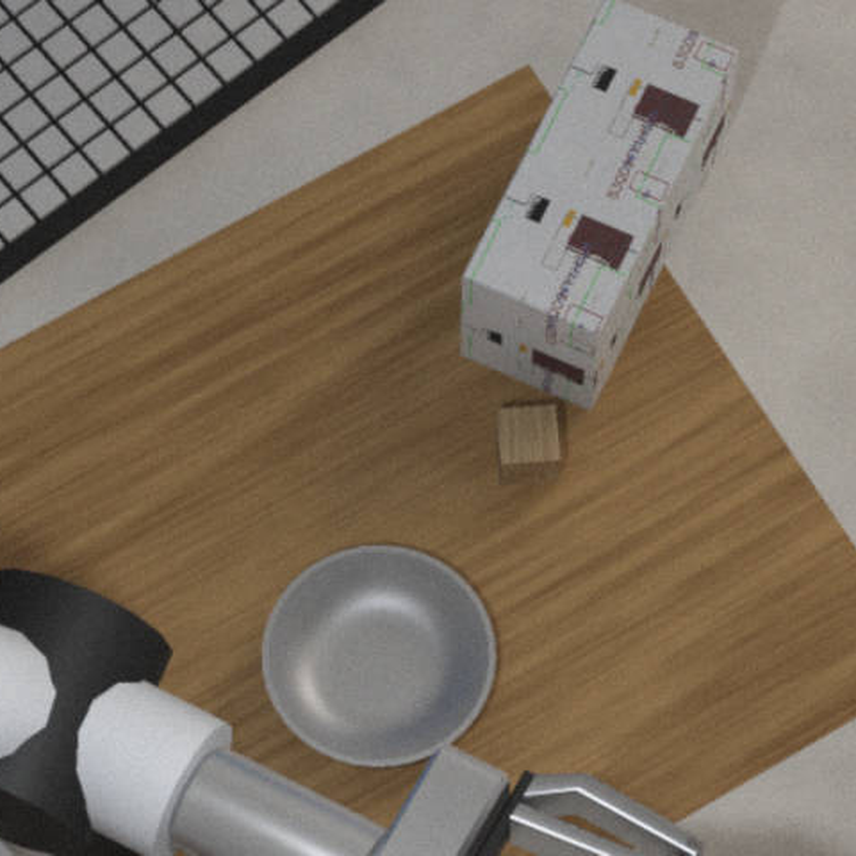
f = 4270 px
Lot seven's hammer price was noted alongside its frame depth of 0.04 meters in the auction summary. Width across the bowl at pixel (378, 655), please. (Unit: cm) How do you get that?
Distance ≈ 195.5 cm
Opposite edges: (263, 656), (494, 656)
Size in pixels = 494 - 263 = 231 px
Real size = distance · size in pixels / focal length = 195.5 · 231 / 4270 = 10.6 cm
